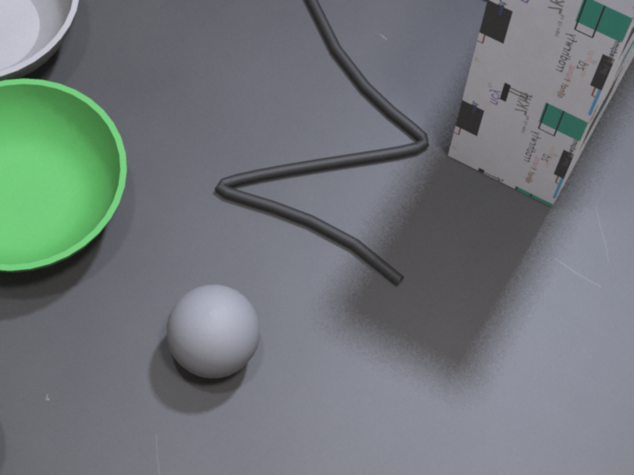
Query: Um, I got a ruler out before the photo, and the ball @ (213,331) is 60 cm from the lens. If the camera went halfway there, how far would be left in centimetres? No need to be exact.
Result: 30 cm
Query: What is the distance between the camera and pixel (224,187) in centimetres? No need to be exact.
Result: Around 67 cm
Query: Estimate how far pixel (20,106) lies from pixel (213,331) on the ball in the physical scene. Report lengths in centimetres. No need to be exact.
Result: Around 16 cm
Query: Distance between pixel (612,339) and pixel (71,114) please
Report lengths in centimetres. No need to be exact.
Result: Around 28 cm
